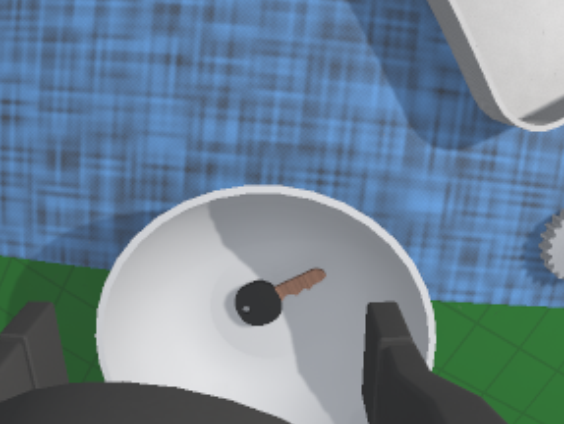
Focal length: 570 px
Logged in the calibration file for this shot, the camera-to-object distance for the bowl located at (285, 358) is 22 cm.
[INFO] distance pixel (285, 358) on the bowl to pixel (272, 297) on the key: 2.8 cm.
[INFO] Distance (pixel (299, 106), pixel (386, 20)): 4.3 cm.
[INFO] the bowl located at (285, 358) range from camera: 22 cm.
